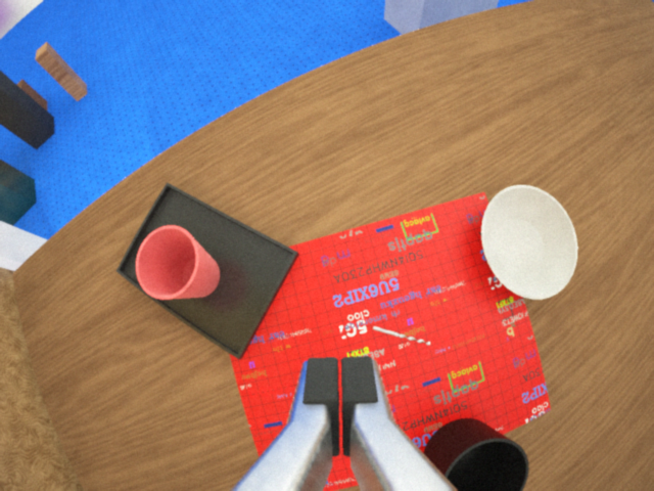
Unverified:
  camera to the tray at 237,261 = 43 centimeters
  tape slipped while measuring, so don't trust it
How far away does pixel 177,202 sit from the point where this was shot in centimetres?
39 centimeters.
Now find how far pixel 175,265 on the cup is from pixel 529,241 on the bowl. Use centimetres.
41.2 centimeters.
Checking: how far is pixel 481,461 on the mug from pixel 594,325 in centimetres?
21.9 centimeters.
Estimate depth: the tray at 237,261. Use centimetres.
36.5 centimeters.
